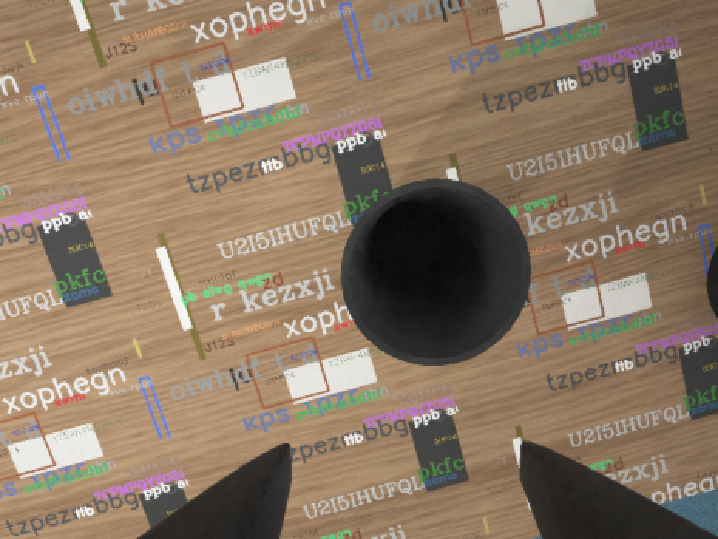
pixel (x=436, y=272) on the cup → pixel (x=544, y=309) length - 83 mm
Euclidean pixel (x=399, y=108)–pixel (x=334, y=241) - 91 mm
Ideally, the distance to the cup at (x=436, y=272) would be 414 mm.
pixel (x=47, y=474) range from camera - 294 mm
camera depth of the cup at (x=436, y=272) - 240 mm
